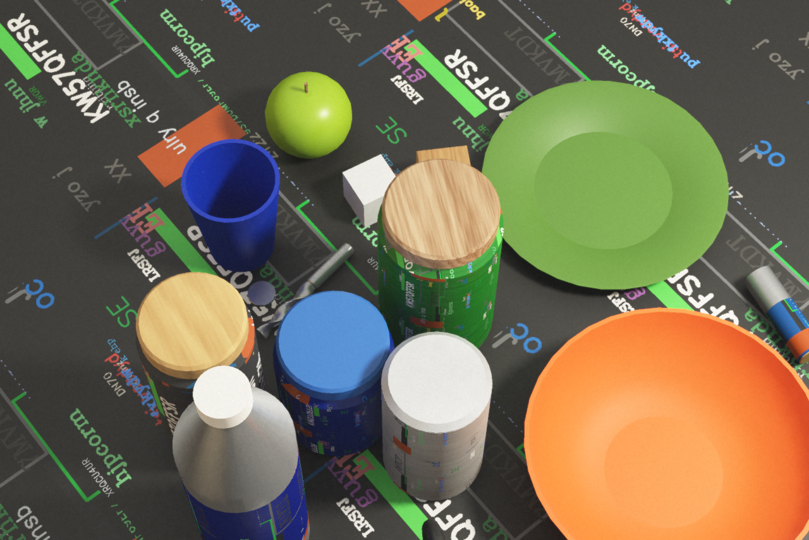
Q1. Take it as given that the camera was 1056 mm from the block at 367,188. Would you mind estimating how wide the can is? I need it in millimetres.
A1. 64 mm

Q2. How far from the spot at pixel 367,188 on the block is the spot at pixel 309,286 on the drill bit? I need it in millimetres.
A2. 81 mm

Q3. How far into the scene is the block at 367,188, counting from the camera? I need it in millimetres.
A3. 1056 mm

